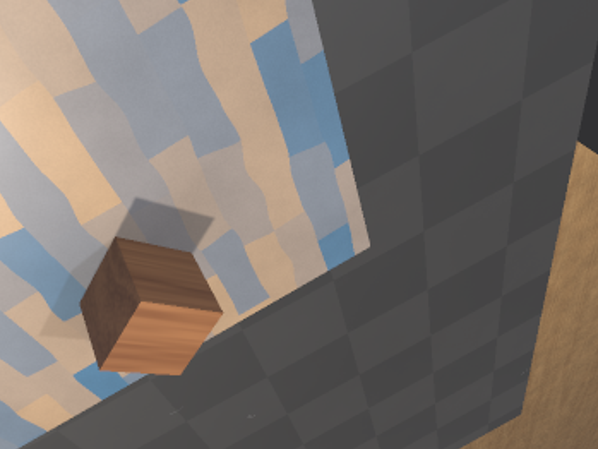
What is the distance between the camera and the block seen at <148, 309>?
around 7.6 inches
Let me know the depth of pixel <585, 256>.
around 77.8 inches
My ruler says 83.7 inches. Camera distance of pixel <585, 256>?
83.7 inches
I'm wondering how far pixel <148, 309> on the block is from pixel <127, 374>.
around 3.8 inches
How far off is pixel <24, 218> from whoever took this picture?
around 8 inches
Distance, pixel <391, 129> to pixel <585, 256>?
around 81.9 inches
